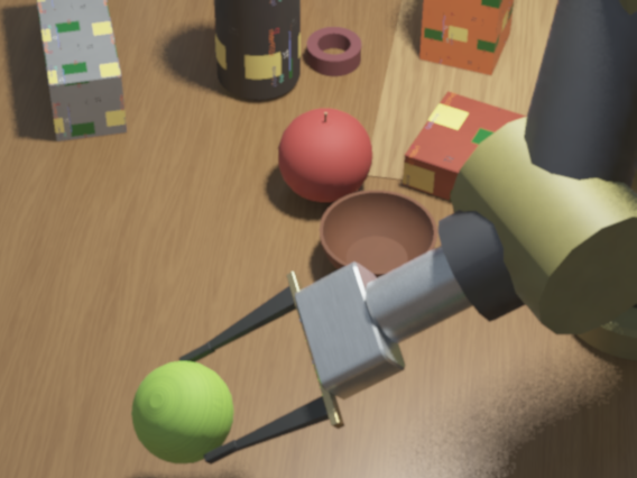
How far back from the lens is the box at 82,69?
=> Around 1.49 m
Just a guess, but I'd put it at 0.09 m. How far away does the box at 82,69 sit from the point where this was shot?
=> Around 1.49 m
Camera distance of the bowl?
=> Around 1.43 m
